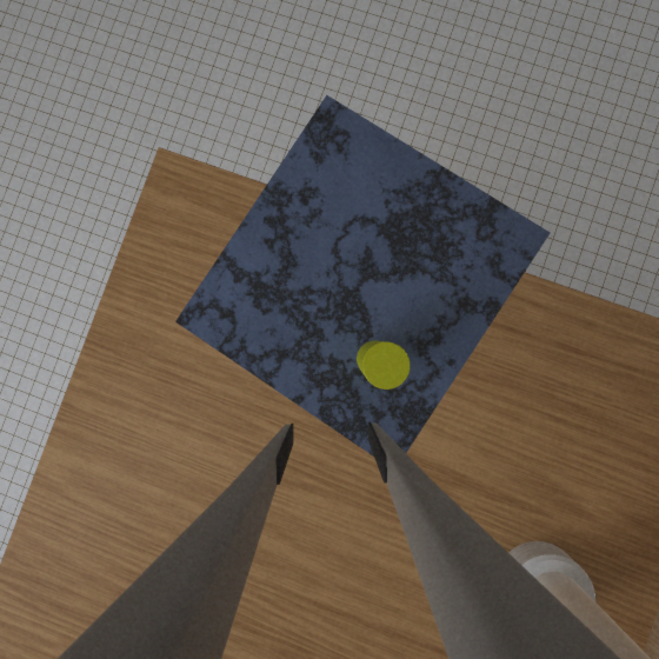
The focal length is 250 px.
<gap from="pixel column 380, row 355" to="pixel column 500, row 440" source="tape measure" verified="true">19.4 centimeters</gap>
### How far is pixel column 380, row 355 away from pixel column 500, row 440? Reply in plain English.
The distance from pixel column 380, row 355 to pixel column 500, row 440 is 19.4 centimeters.

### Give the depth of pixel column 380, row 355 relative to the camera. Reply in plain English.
Seen from the camera, pixel column 380, row 355 lies at a depth of 22.7 centimeters.

